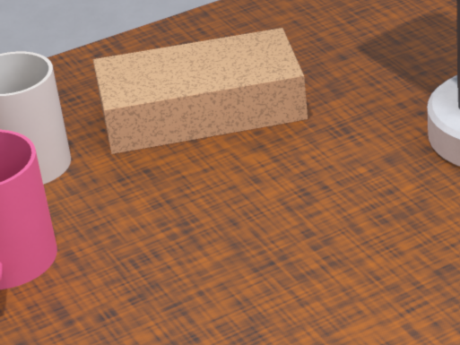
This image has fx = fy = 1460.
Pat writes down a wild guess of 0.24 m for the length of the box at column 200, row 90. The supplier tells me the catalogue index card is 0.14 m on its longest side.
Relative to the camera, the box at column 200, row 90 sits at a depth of 1.26 m.
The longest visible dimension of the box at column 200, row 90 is 0.18 m.
